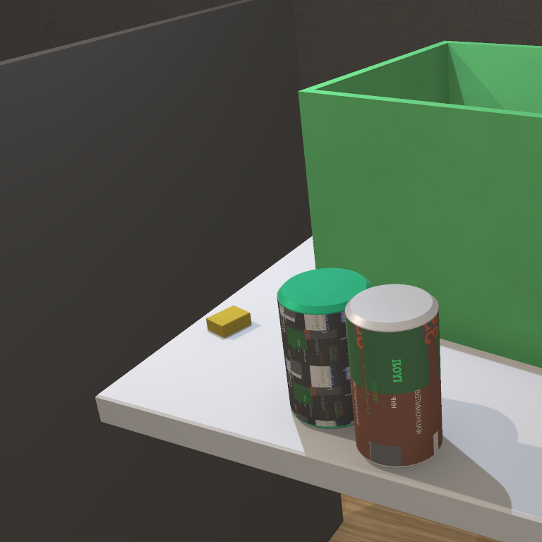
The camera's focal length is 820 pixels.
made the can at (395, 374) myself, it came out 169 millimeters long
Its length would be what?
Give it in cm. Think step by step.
Real span ≈ 16.9 cm (your figure)
So the length is 16.9 cm.
